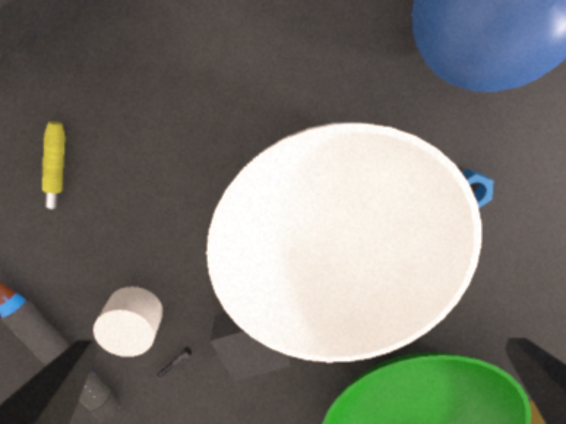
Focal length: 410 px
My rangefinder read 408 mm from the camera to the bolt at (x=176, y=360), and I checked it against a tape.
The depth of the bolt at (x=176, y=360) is 408 mm.
